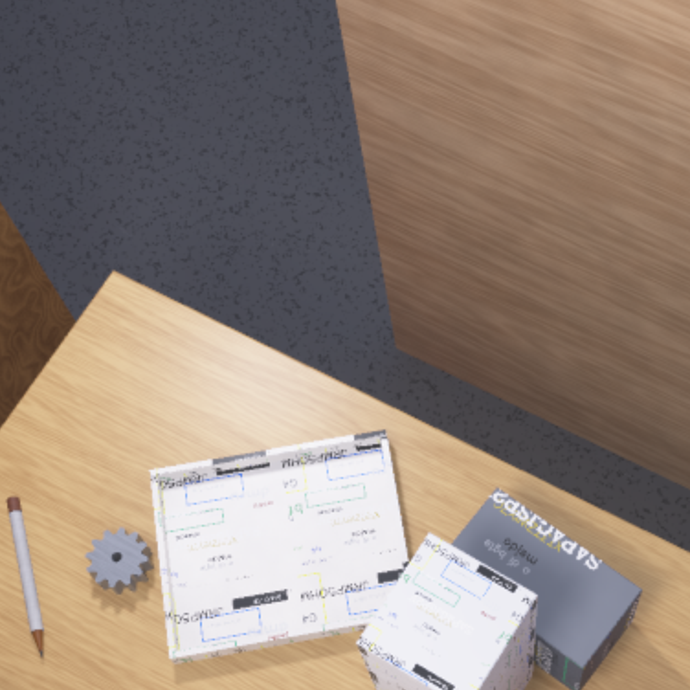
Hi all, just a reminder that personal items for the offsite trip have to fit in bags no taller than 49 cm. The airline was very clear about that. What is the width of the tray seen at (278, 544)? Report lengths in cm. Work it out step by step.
Depth: about 93.0 cm
Edge pixels: (159, 567), (400, 525)
Size in pixels = sqrt((400 - 159)^2 + (567 - 525)^2) = 245 px
Focal length: about 1350 px
True size = depth * size in pixels / focal length = 93.0 * 245 / 1350 = 16.9 cm
